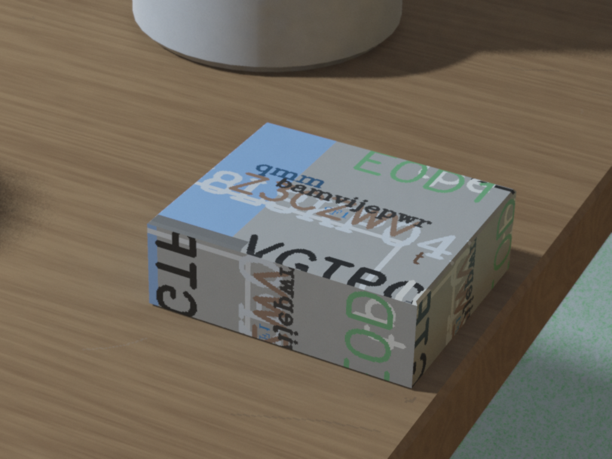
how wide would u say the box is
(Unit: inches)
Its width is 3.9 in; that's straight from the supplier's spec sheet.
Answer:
3.9
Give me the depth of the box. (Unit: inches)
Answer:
19.7
